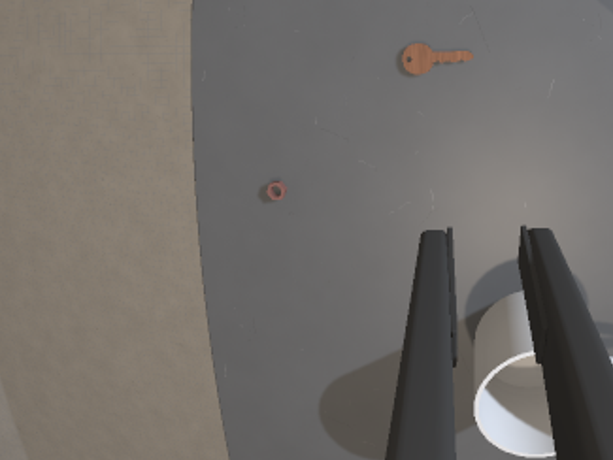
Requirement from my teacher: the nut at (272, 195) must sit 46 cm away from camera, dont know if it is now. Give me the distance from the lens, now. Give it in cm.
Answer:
44 cm
